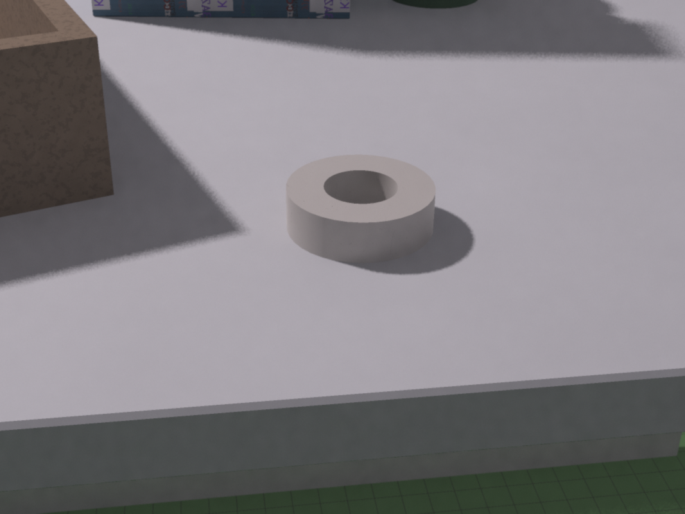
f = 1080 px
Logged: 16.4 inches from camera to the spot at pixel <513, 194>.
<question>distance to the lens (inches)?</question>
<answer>16.4 inches.</answer>
